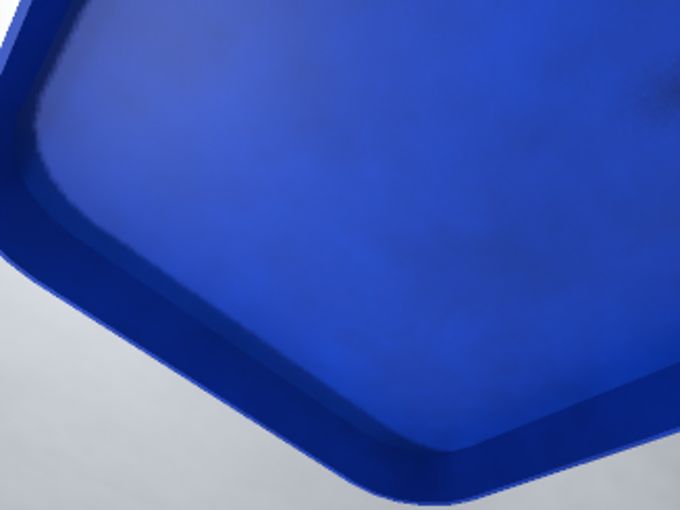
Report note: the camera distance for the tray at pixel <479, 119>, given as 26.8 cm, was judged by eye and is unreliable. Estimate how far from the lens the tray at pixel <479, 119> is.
21.2 cm

